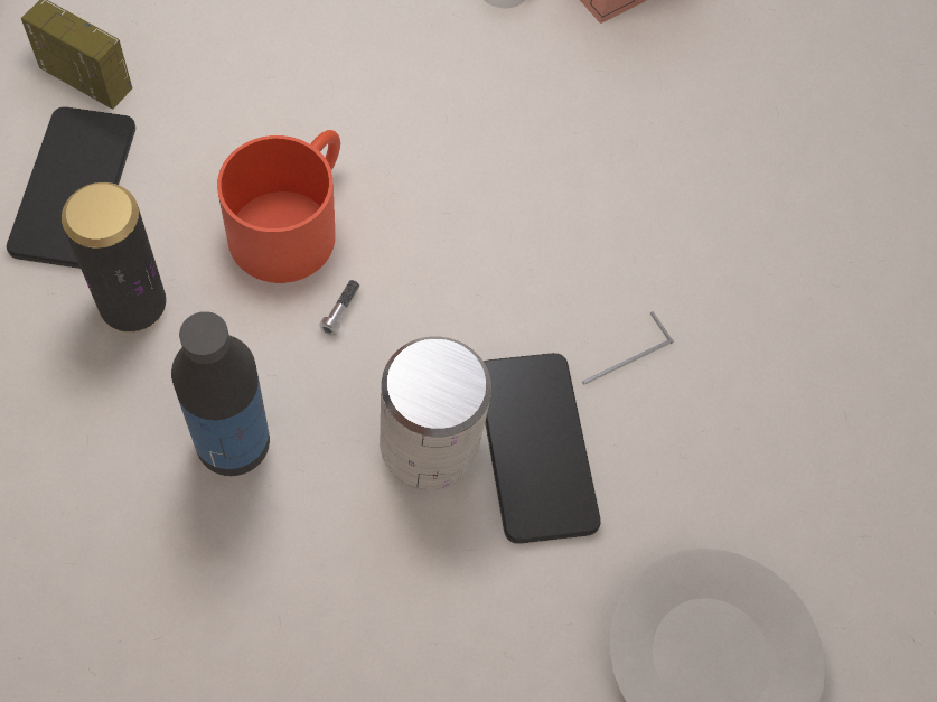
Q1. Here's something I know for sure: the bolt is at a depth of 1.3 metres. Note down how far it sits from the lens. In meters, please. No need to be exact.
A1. 1.3 metres

